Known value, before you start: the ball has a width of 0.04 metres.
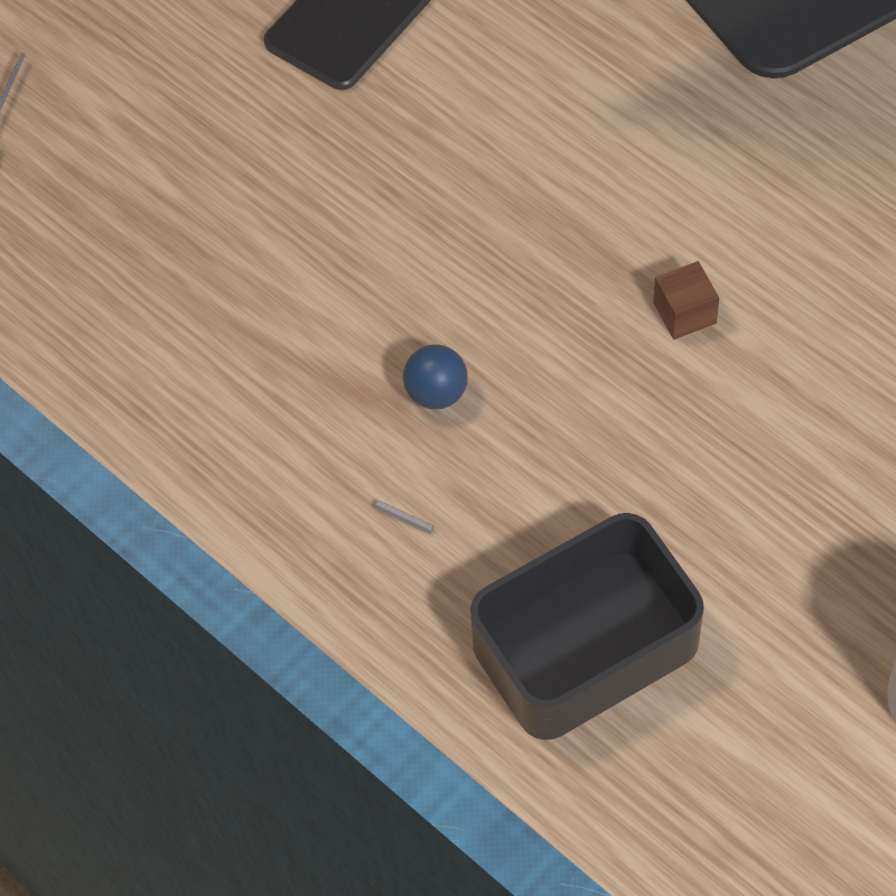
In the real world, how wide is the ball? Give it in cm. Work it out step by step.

Physical span ≈ 4.0 cm (from the question)
So the width is 4.0 cm.
